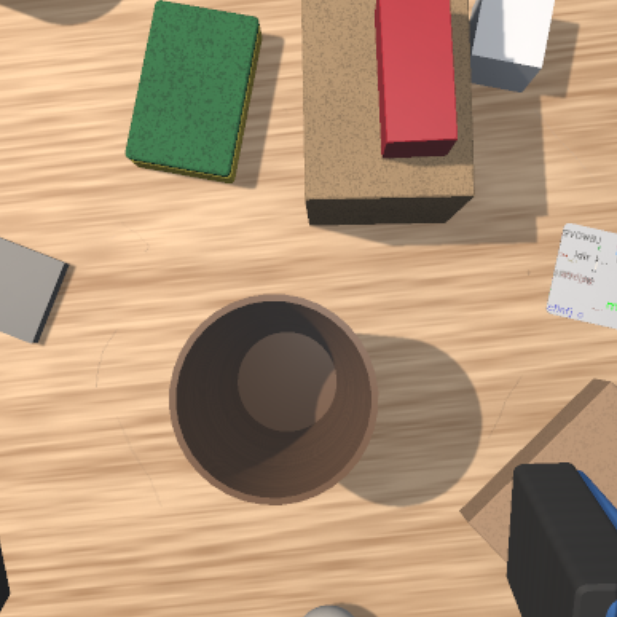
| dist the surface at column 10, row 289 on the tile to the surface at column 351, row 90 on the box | 22.6 cm. |
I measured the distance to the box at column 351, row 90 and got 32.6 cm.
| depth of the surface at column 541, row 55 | 36.8 cm. |
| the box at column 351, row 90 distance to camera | 32.6 cm. |
